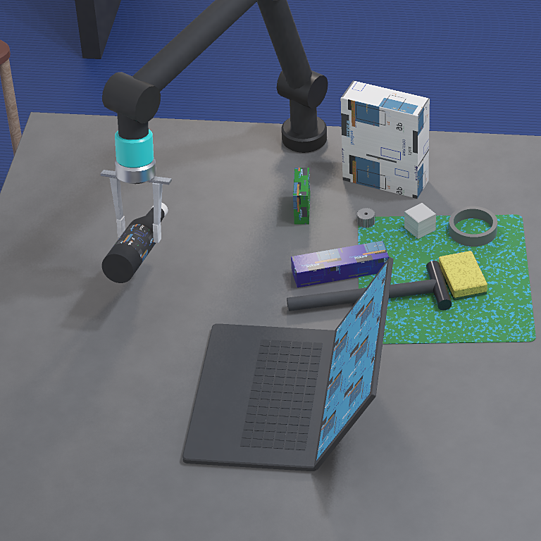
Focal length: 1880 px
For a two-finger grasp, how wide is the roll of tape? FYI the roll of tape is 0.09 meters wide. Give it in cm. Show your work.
Actual size = 9.0 cm (given)
There's nothing to calculate: the width is 9.0 cm.
